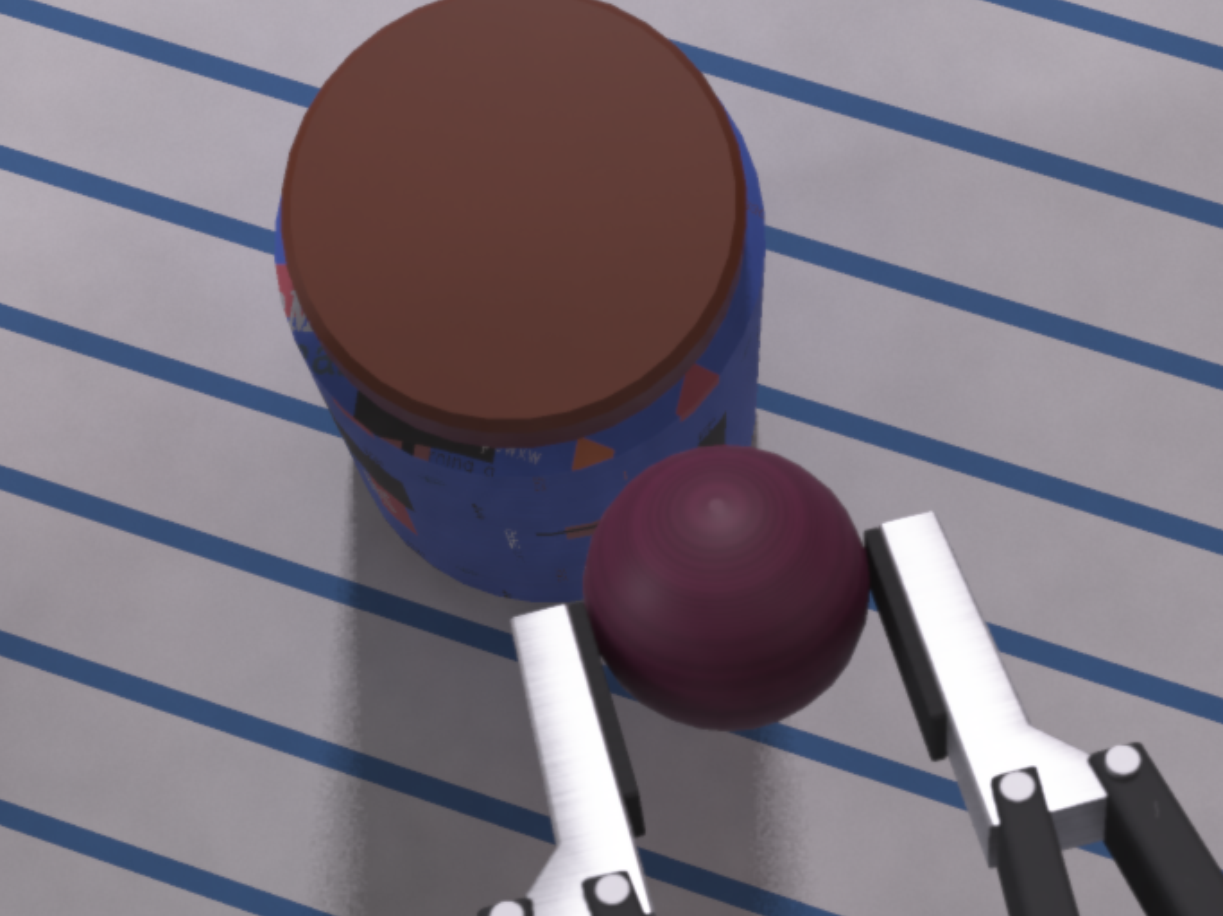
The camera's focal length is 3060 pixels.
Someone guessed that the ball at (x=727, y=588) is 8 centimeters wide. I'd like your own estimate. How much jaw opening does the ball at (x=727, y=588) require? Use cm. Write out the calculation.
Depth ≈ 44.9 cm
Endpoints: (593, 626), (863, 548)
Span in pixels = √((863 - 593)² + (626 - 548)²) = 281 px
True span = depth · span in pixels / focal length = 44.9 · 281 / 3060 = 4.1 cm
